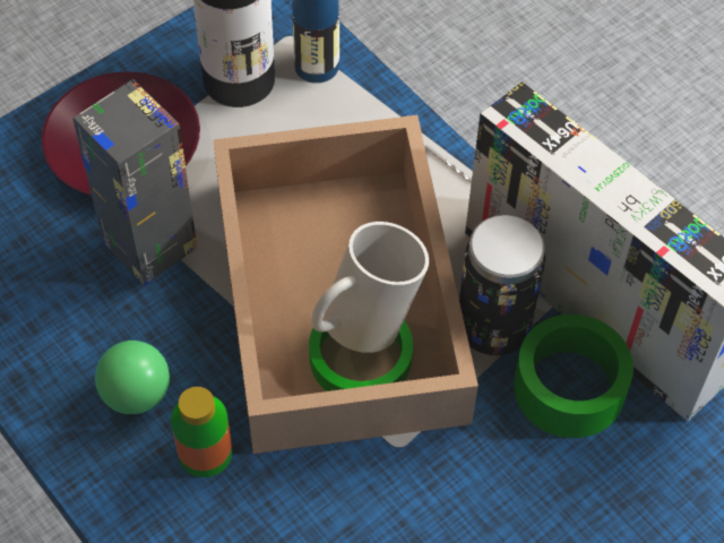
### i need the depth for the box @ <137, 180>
1.31 metres.

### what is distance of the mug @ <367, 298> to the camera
1.3 metres.

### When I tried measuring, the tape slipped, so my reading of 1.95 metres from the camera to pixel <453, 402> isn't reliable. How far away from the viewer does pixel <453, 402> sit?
1.32 metres.

